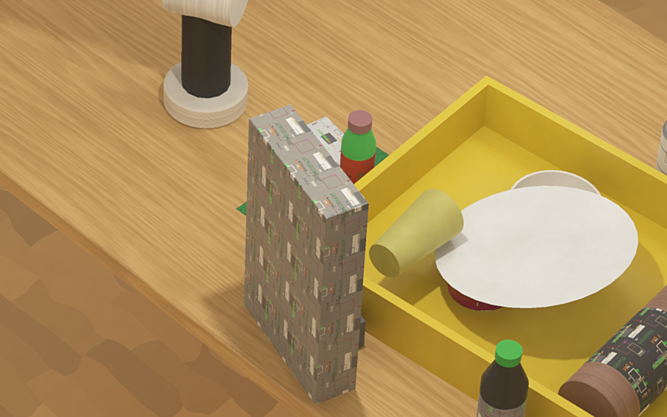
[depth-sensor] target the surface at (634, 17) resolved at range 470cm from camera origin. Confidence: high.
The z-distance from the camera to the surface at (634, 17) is 470cm.
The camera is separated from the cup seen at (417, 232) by 324cm.
